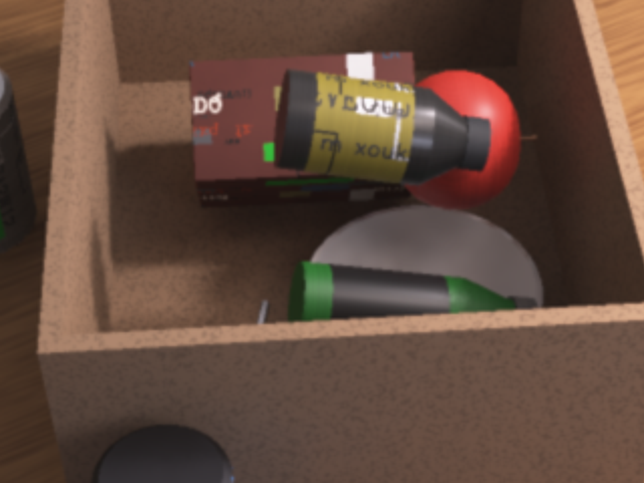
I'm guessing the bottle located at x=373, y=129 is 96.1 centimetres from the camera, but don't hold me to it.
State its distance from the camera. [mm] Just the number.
850
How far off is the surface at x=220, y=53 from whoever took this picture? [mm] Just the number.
1118
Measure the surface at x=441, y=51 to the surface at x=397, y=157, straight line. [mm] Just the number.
288
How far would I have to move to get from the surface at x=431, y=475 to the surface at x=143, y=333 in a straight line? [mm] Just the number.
179
